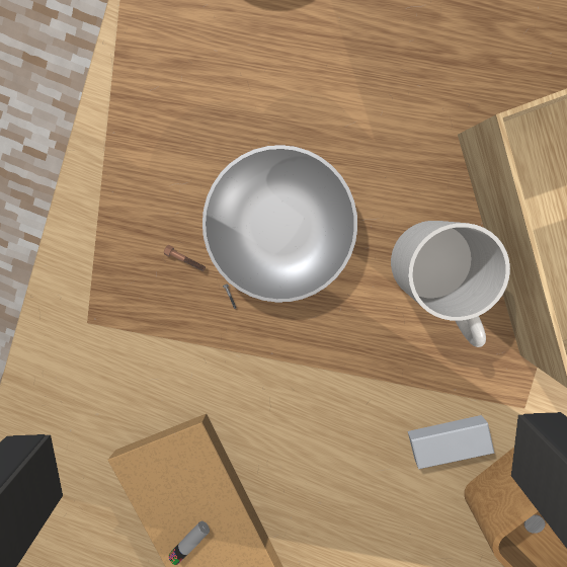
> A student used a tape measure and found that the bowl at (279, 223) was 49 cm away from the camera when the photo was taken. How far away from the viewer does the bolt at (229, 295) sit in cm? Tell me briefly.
The depth is 50.8 centimetres.
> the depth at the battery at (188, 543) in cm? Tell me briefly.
The camera is 52.8 centimetres from the battery at (188, 543).
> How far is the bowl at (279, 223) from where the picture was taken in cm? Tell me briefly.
The depth is 49 centimetres.
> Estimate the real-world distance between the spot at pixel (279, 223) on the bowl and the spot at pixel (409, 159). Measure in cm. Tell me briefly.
Straight line: 15.9 centimetres.
